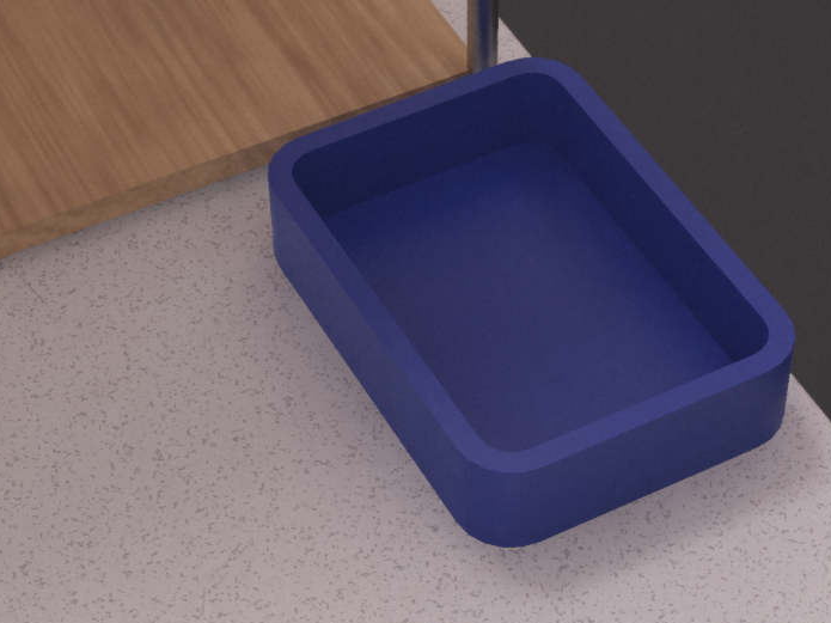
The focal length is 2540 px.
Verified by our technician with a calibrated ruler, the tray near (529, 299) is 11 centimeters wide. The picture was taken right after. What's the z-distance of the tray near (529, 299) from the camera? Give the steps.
Actual size = 11.0 cm, as given
Opposite edges: (372, 399), (677, 188)
Size in the image = √((677 - 372)² + (399 - 188)²) = 371 px
Depth = focal length · actual size / size in the image = 2540 · 11.0 / 371 = 75.3 cm
